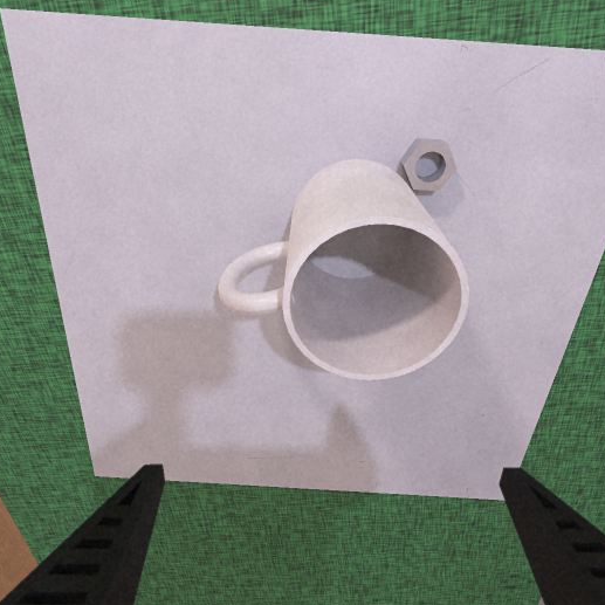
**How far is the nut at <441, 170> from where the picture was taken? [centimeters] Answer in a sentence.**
The nut at <441, 170> has a depth from the camera of 26.5 cm.

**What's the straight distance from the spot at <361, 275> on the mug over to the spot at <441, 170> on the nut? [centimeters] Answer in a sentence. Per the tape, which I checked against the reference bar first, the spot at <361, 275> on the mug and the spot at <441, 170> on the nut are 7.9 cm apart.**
Between the spot at <361, 275> on the mug and the spot at <441, 170> on the nut, the distance is 7.9 cm.

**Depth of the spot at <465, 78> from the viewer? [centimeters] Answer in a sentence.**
The camera sees the spot at <465, 78> at a depth of 25.1 cm.

